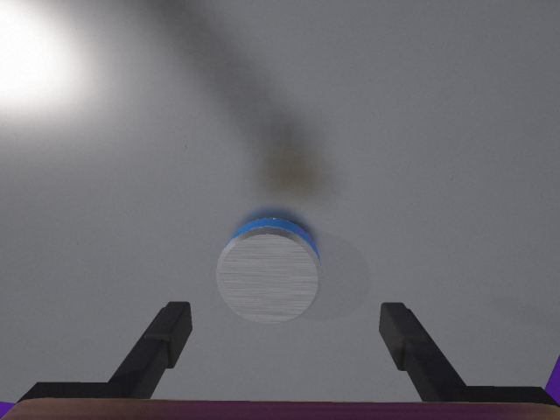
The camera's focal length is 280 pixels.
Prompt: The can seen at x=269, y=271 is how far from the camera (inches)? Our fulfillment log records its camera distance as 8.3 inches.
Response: 8.3 inches.

